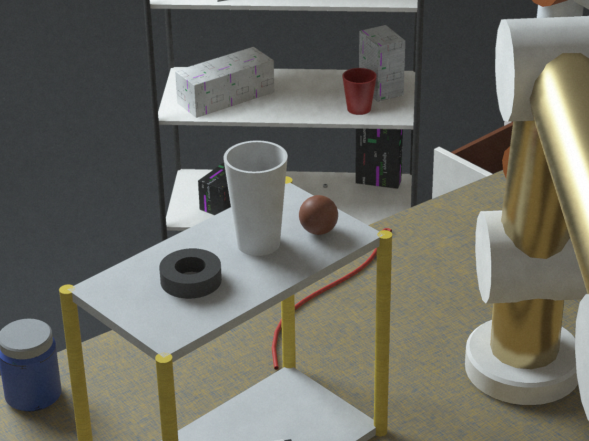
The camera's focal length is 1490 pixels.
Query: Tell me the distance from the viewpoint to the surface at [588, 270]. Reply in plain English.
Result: Close to 1.31 meters.
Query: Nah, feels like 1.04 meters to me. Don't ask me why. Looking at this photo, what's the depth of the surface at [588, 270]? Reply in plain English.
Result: Depth: 1.31 meters.
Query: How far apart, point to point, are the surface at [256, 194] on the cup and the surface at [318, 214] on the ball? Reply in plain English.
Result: The distance is about 0.09 meters.
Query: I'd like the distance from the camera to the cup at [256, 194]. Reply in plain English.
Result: Roughly 1.53 meters.
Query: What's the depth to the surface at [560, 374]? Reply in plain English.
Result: Somewhere near 1.79 meters.
